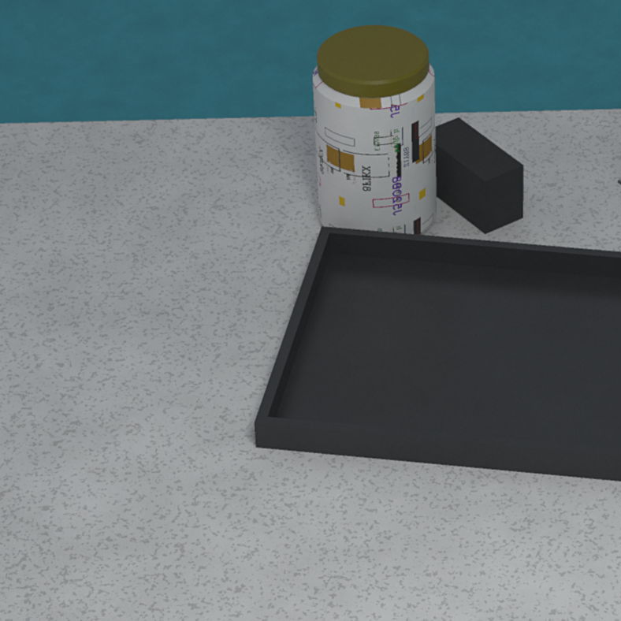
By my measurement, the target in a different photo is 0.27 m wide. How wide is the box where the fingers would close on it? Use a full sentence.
The span of the box from edge to edge is 0.08 m.

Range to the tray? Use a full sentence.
The depth of the tray is 2.01 m.

